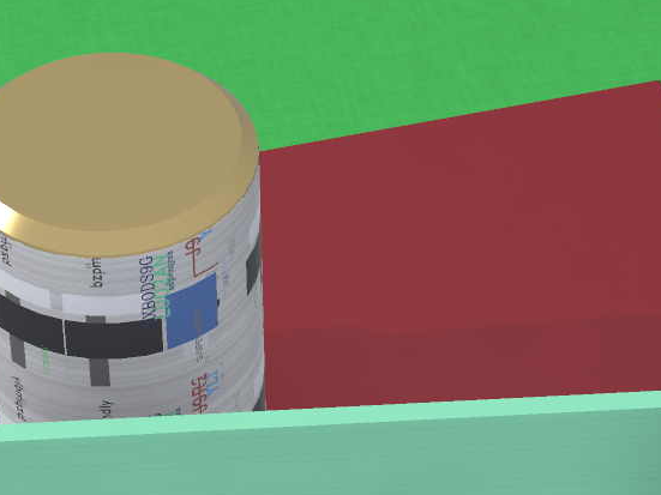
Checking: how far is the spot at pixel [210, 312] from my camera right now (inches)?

Looks like 33.3 inches.

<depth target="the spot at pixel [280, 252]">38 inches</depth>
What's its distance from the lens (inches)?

From what you told me, 38 inches.

